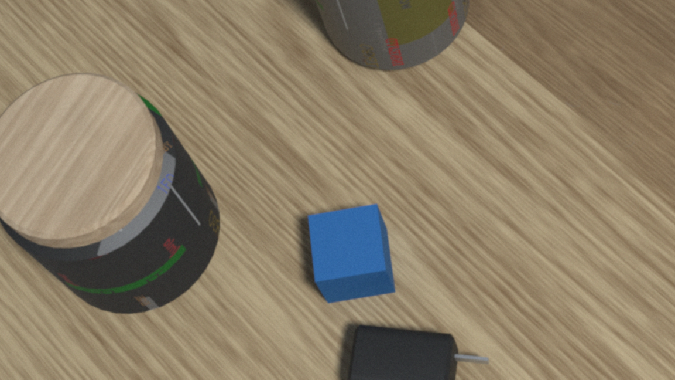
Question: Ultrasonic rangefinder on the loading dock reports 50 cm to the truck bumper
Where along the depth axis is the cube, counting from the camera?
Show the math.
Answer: Physical size ≈ 3.5 cm
Opposite edges: (312, 260), (389, 247)
Size in the image = √((389 − 312)² + (260 − 247)²) = 78 px
Focal length ≈ 1330 px
Depth = focal length × physical size / size in the image = 1330 × 3.5 / 78 = 59.7 cm
